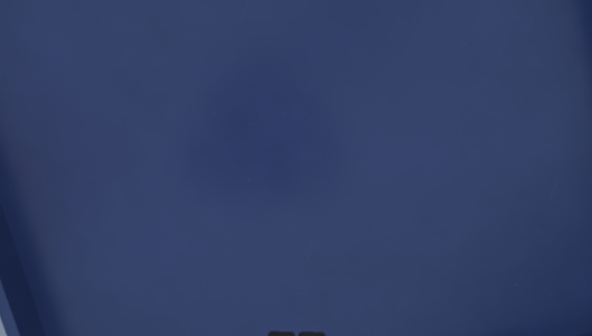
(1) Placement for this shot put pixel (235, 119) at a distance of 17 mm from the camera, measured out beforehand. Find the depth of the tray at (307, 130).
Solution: 225 mm
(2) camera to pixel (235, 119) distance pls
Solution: Roughly 221 mm. The 17 mm figure must have the wrong number or unit.
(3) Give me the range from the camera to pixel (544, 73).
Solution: 229 mm
